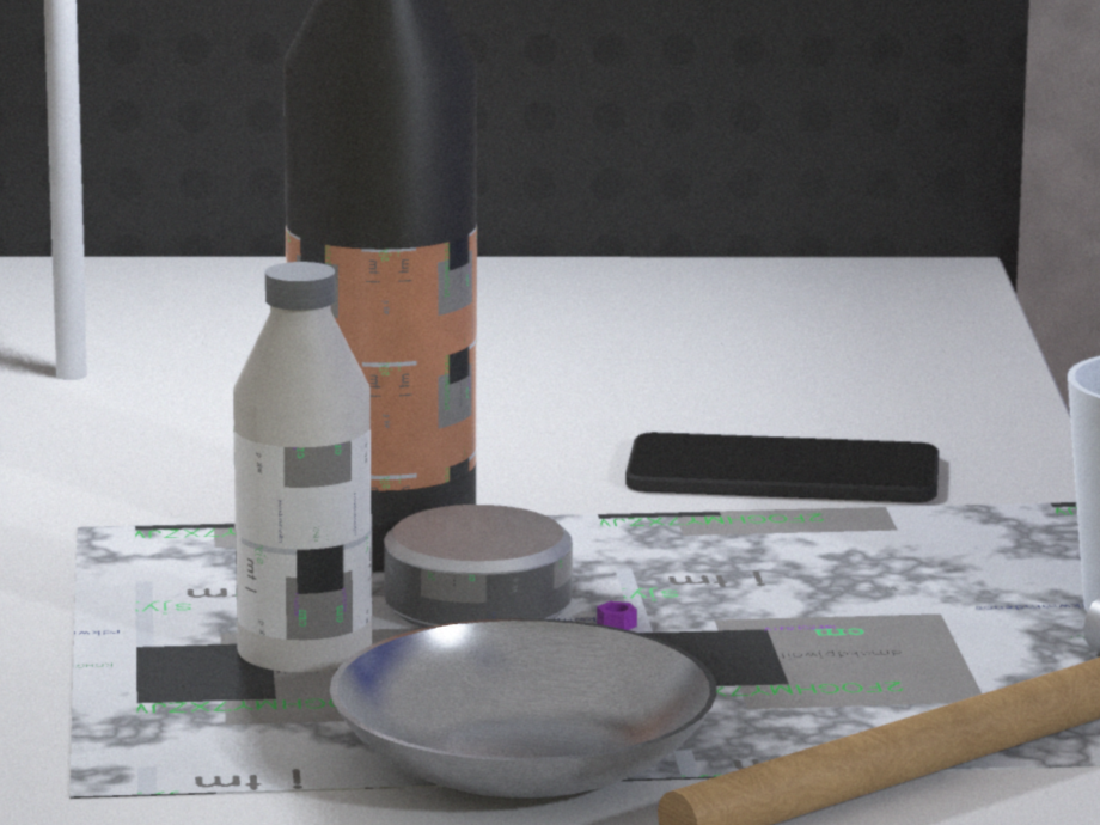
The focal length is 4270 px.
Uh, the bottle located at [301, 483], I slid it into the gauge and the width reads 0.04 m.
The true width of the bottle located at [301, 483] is 0.04 m.
